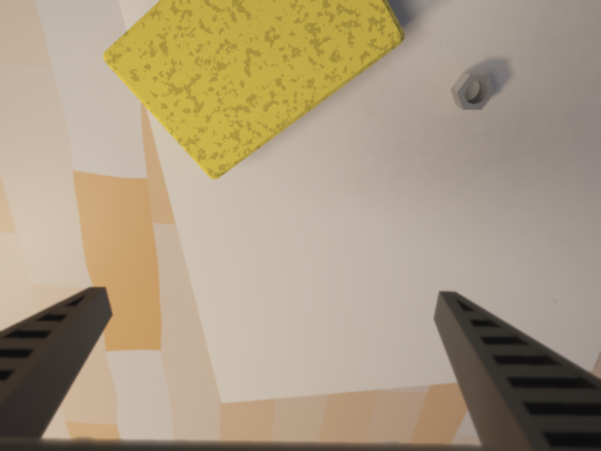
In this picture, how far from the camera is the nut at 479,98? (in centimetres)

19.3 cm

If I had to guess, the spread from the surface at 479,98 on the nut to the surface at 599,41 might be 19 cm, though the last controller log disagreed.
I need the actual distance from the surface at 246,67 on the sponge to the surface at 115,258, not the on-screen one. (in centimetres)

14.3 cm

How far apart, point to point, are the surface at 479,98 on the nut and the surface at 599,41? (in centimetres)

6 cm

